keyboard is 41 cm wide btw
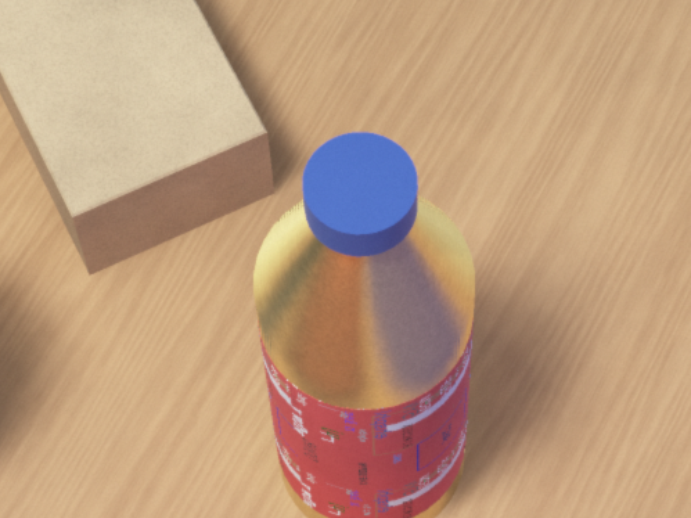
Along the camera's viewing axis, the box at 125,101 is 76.6 cm out.
